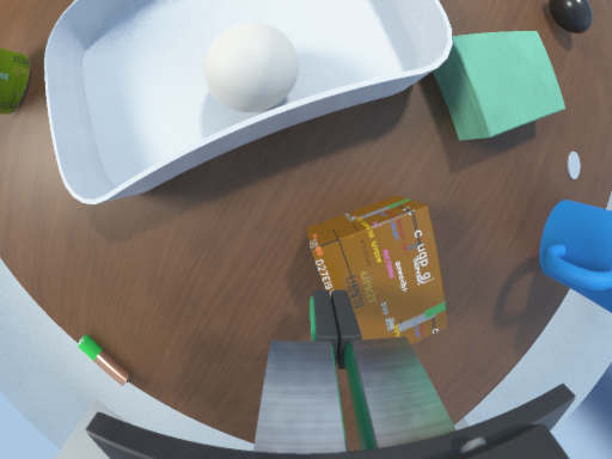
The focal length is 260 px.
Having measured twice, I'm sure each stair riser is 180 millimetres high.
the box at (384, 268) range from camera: 100 millimetres.
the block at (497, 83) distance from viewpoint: 88 millimetres.
